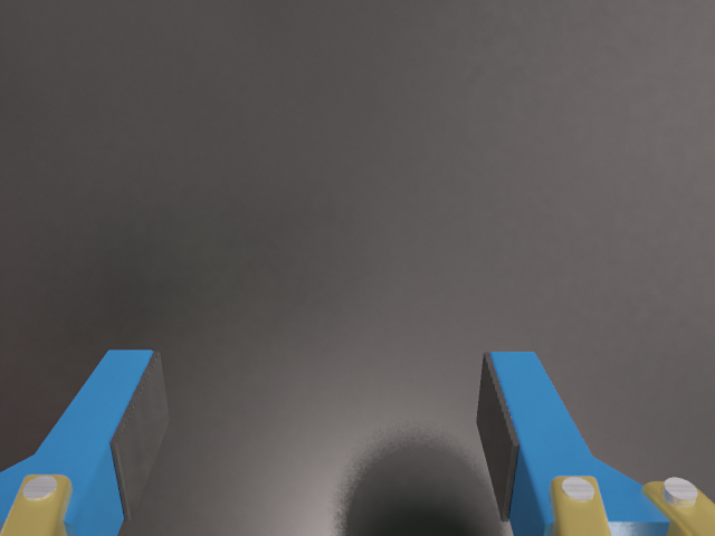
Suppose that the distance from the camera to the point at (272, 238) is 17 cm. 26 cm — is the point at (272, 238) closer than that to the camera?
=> Yes.
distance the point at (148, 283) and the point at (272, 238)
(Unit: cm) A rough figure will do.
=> 3
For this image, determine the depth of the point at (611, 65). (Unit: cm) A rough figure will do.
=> 19
